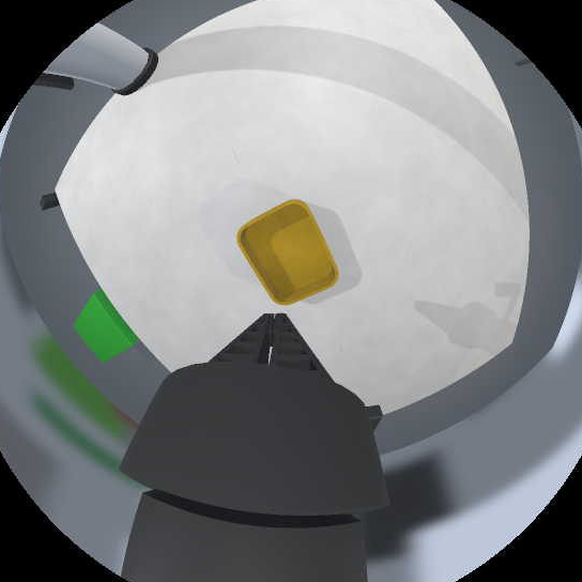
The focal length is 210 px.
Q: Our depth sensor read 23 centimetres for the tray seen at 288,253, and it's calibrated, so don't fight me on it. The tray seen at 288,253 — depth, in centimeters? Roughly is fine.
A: The stated value is 23 centimetres.
